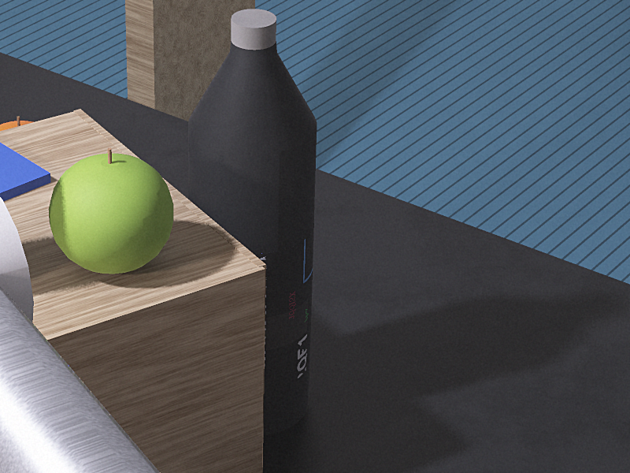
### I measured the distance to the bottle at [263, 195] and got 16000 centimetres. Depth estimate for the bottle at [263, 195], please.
That 16000 centimetres doesn't fit this picture. I'd estimate 133 centimetres.

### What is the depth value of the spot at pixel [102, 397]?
Approximately 125.3 centimetres

